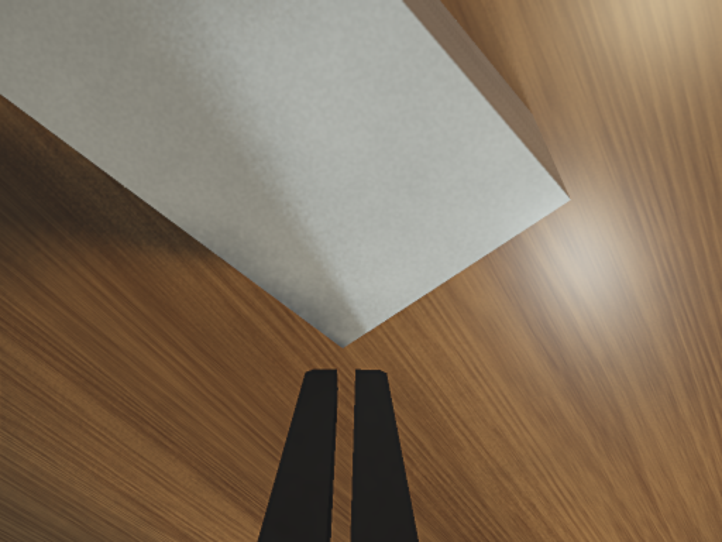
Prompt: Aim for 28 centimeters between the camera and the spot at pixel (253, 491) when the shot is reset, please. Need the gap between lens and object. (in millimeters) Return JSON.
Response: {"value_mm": 233}

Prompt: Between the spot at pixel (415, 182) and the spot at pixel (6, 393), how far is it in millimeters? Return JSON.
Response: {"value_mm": 176}

